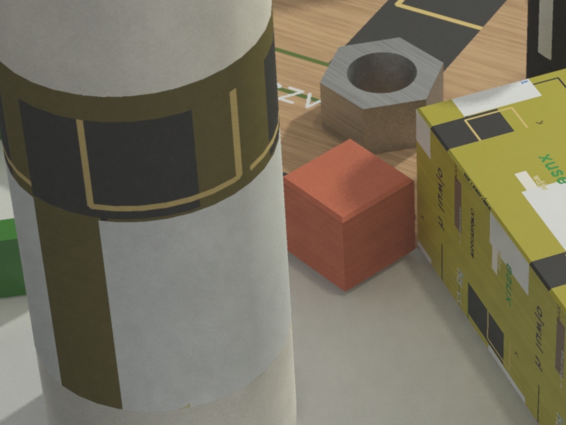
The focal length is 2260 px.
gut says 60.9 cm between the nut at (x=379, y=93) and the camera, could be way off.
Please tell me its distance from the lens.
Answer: about 81.2 cm
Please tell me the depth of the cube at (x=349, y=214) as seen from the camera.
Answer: about 71.5 cm
